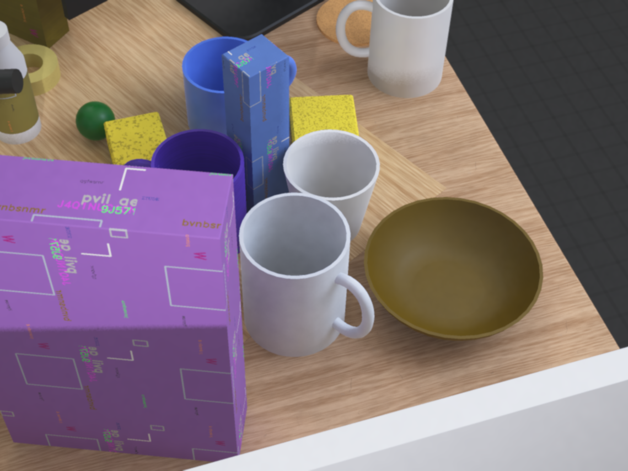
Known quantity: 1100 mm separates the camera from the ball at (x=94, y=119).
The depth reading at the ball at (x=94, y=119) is 1100 mm.
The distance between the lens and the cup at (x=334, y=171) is 1056 mm.
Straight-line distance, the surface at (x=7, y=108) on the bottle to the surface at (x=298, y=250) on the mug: 351 mm.
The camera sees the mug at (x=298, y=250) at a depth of 988 mm.
